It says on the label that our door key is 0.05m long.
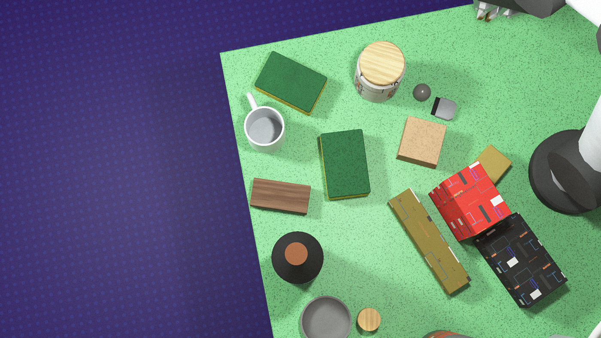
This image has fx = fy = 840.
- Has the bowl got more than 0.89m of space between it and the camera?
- Yes
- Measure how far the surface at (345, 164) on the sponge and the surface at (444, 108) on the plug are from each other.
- 0.2m
